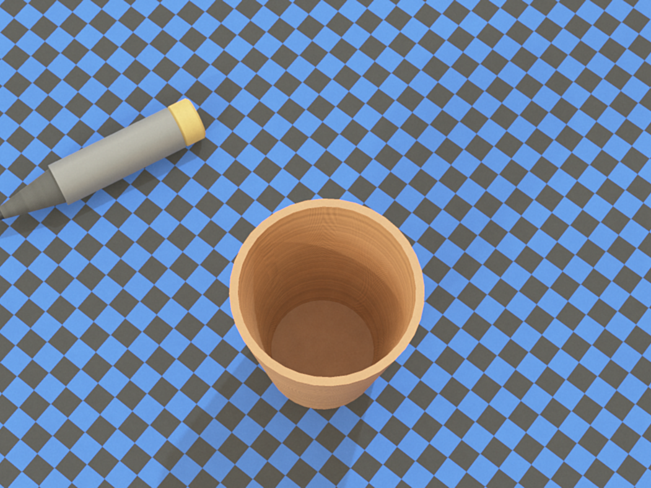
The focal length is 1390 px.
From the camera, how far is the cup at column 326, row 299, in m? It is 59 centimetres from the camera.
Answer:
0.59 m.
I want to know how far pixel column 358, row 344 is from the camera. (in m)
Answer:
0.585 m.
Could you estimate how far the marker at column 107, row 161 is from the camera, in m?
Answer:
0.594 m.
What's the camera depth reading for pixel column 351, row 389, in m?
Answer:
0.516 m.
